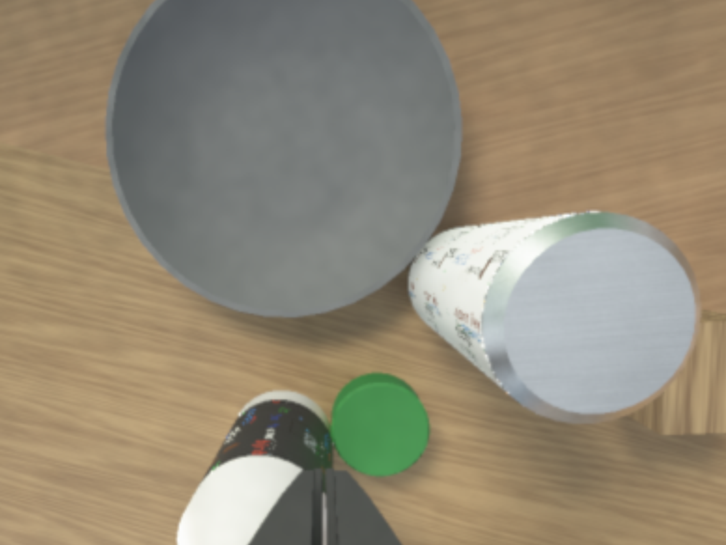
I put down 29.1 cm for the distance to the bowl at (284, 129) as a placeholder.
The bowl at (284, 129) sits 24.7 cm from the camera.
